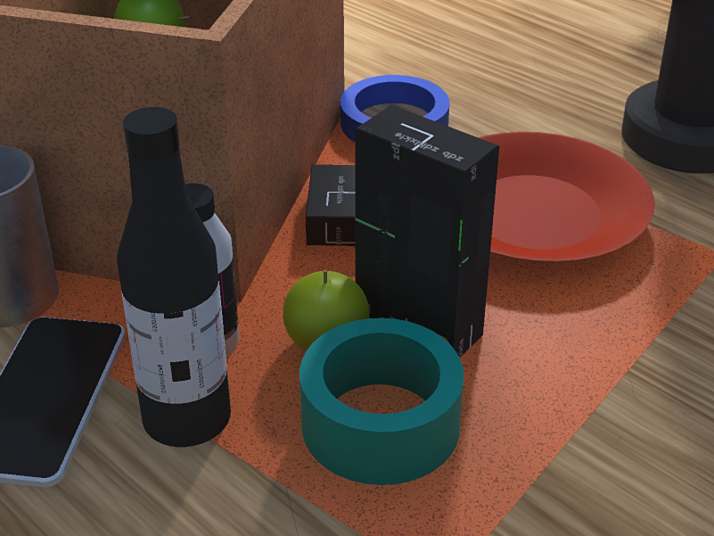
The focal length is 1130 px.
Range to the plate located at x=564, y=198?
96.8 cm.
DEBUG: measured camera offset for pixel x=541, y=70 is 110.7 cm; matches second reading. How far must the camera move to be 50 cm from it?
60.7 cm.
